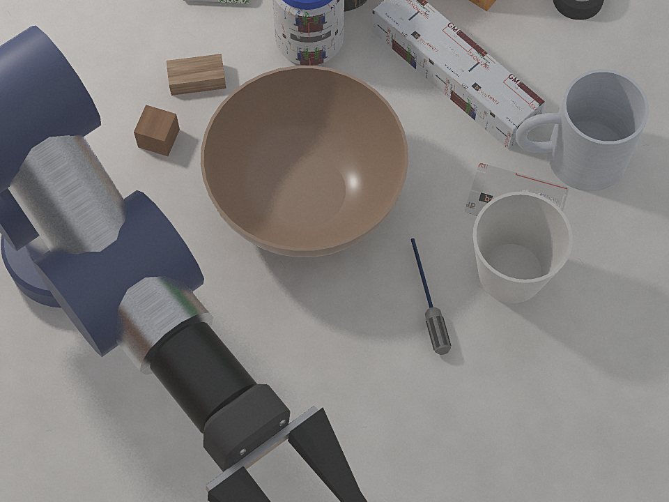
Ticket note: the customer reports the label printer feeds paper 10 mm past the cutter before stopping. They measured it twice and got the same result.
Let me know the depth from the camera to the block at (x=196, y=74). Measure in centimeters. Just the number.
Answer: 128
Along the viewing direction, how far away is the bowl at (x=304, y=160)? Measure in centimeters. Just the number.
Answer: 126.2
